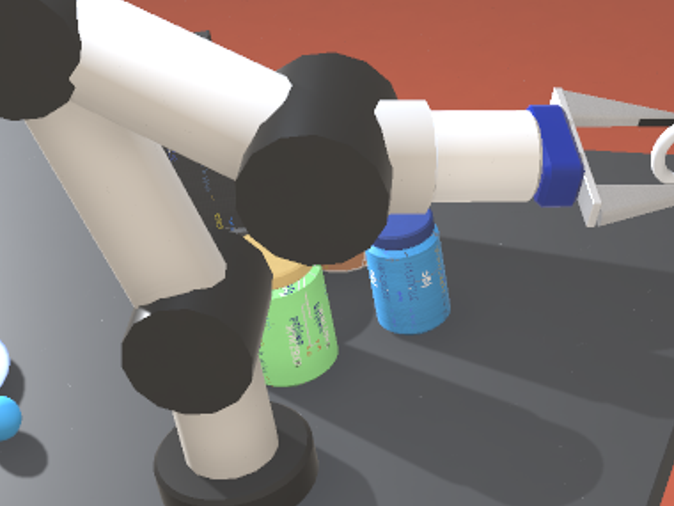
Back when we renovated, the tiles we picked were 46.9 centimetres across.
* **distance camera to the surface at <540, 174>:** 119 centimetres
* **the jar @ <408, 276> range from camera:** 154.5 centimetres
